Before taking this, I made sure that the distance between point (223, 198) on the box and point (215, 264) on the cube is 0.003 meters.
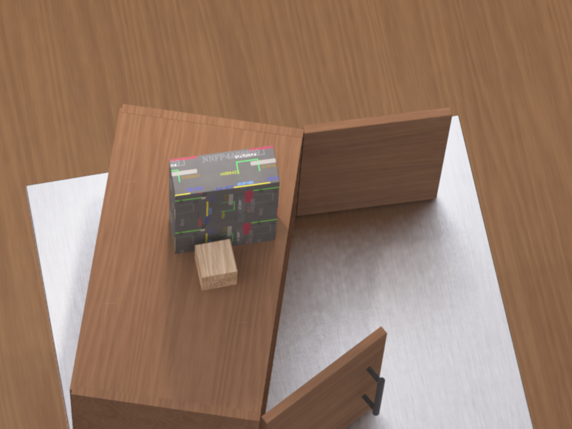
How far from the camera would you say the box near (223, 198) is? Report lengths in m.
4.48 meters
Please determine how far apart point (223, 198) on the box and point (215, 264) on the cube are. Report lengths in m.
That 0.003 meters doesn't fit this picture. I'd estimate 0.14 meters.
